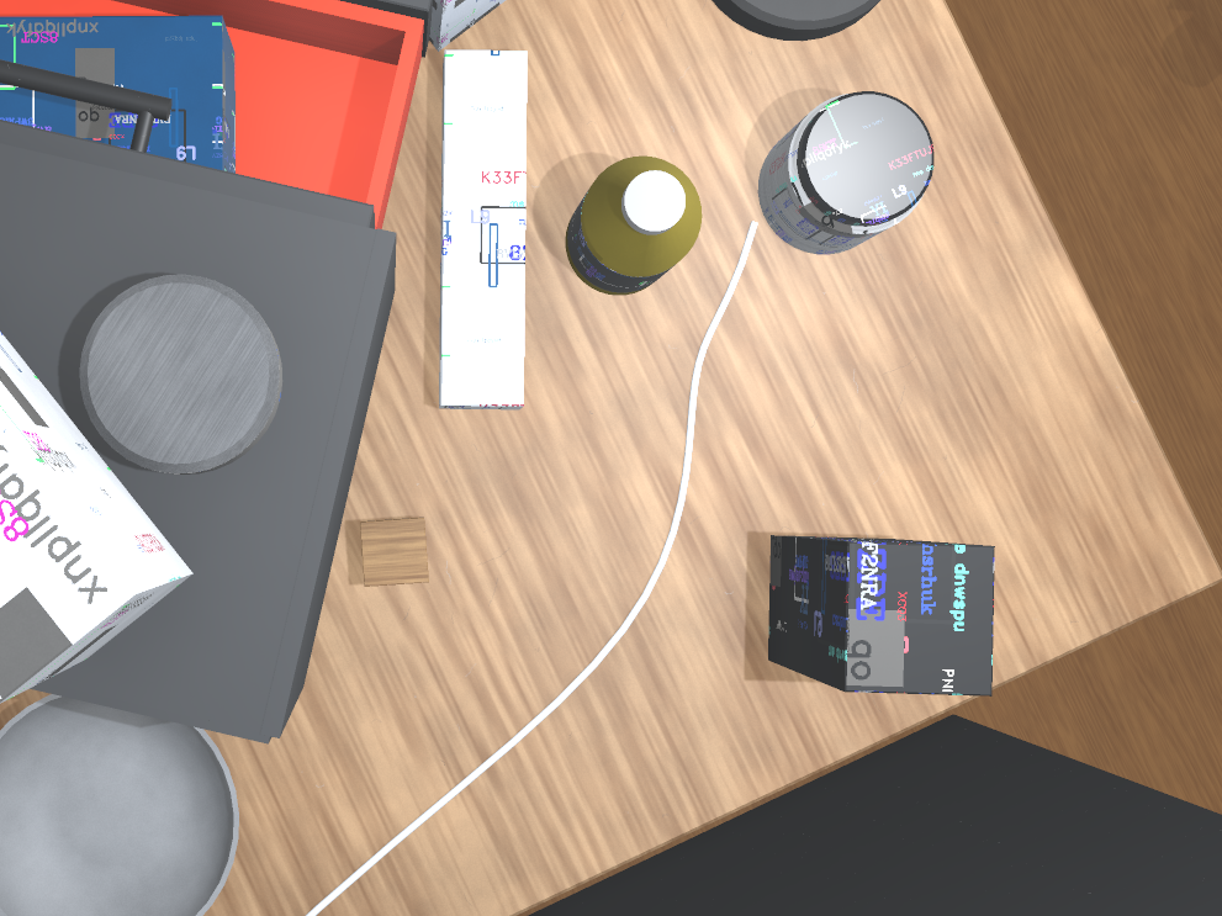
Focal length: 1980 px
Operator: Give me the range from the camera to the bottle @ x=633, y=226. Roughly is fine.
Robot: ~98 cm.
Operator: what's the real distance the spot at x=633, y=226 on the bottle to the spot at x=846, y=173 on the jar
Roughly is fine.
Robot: ~12 cm.
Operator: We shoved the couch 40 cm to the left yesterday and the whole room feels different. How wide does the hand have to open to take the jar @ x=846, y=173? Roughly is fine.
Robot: ~7 cm.
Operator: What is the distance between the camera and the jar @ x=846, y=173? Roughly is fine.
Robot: ~101 cm.
